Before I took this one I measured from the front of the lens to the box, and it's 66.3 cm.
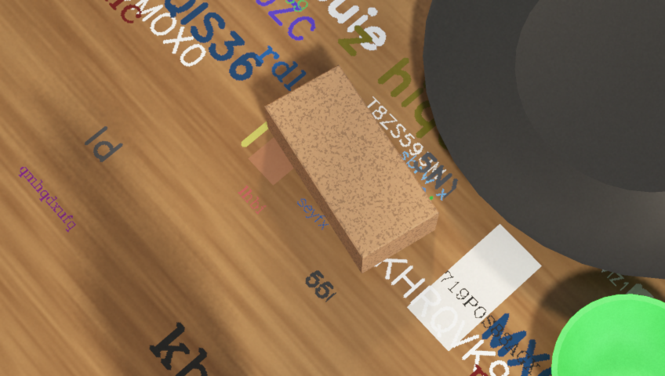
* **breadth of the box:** 5.3 cm.
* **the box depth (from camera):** 66.3 cm.
